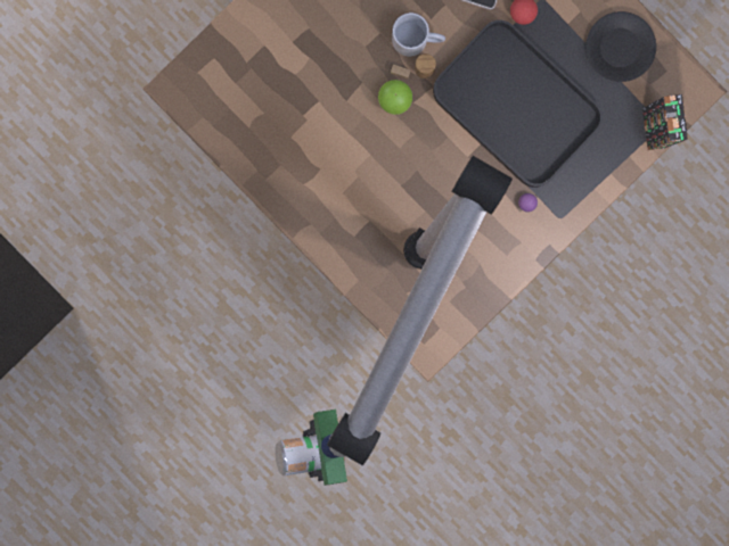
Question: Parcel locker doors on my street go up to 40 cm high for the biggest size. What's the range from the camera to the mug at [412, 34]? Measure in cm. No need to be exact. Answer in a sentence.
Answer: Relative to the camera, the mug at [412, 34] sits at a depth of 242 cm.

